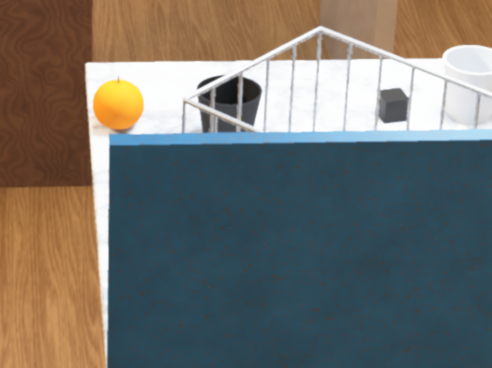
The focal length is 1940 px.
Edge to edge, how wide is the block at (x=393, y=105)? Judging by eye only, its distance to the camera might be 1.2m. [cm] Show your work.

Distance from the camera ≈ 256.4 cm
Endpoints: (380, 105), (407, 105)
Span in pixels = 407 - 380 = 27 px
Real span = distance from the camera · span in pixels / focal length = 256.4 · 27 / 1940 = 3.6 cm
